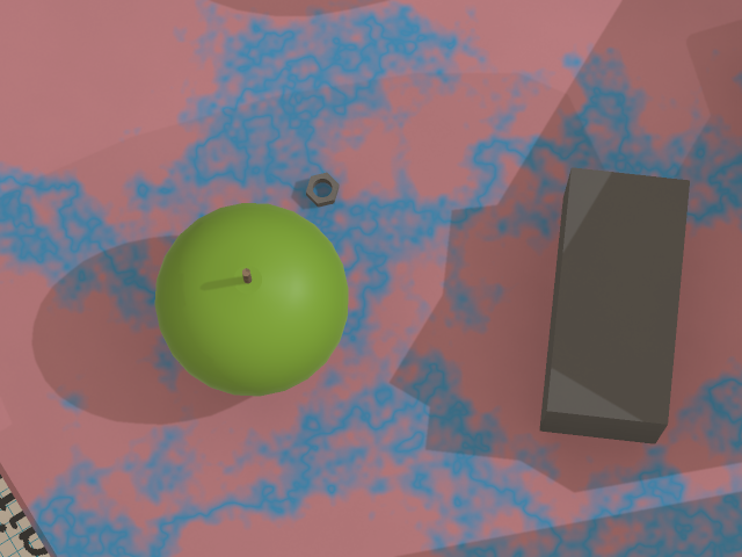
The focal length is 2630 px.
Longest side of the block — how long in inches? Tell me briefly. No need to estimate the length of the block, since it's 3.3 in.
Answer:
3.3 in.
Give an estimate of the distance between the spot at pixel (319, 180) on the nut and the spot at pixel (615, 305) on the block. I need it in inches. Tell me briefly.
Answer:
I get 4.3 in.
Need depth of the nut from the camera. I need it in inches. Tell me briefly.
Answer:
The depth is 33.7 in.
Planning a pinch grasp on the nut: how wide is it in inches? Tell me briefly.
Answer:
0.4 in
